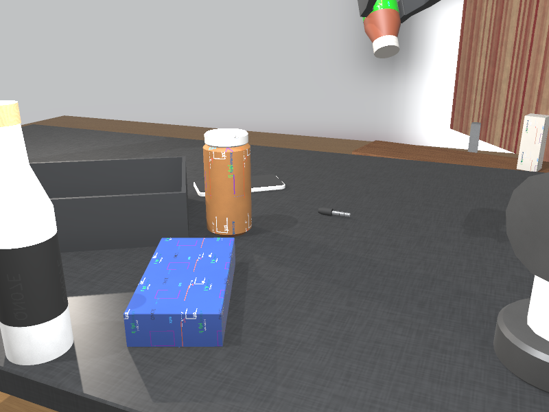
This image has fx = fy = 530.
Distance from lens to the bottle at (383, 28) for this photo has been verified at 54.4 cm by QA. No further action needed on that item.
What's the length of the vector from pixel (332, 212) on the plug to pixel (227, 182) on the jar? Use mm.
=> About 170 millimetres
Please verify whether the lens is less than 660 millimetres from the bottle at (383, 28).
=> Yes
